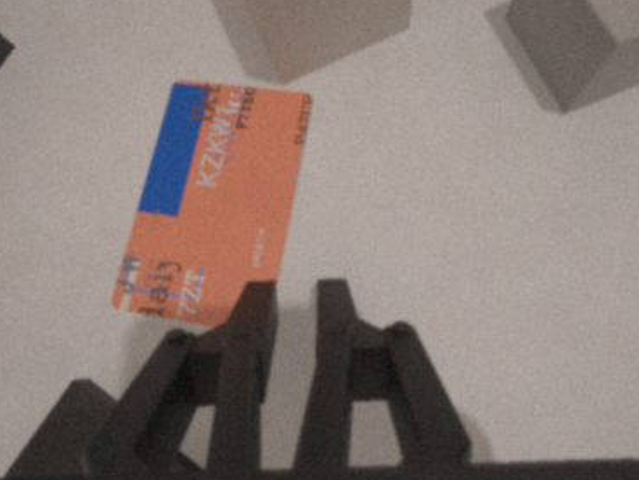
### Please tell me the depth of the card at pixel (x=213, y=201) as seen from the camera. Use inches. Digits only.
6.7

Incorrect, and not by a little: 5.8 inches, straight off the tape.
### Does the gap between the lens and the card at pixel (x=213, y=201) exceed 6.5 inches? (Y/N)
N.

